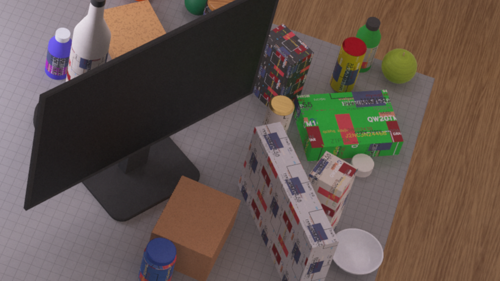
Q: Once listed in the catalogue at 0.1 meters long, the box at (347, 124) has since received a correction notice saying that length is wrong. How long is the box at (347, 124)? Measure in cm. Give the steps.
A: Depth: about 386.7 cm
Opposite edges: (298, 128), (396, 121)
Size in pixels = sqrt((396 - 298)^2 + (128 - 121)^2) = 98 px
Focal length: about 1840 px
Real size = depth * size in pixels / focal length = 386.7 * 98 / 1840 = 20.6 cm
